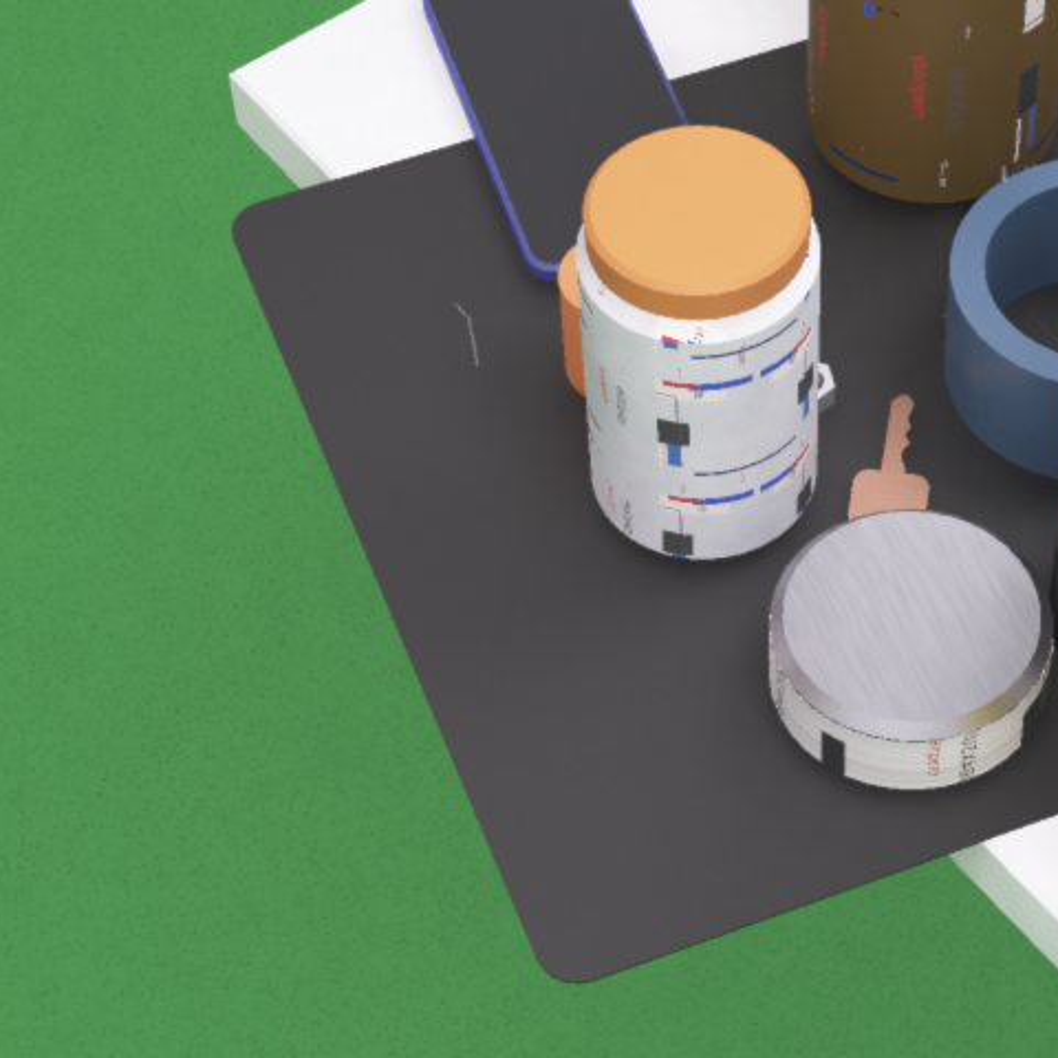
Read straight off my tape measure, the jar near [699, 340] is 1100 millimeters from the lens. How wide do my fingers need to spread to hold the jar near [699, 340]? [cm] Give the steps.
Distance from the camera = 110.0 cm, as given
Opposite edges: (583, 342), (818, 342)
Size in the image = 818 − 583 = 235 px
Focal length ≈ 3360 px
Real size = distance from the camera × size in the image ÷ focal length = 110.0 × 235 ÷ 3360 = 7.7 cm
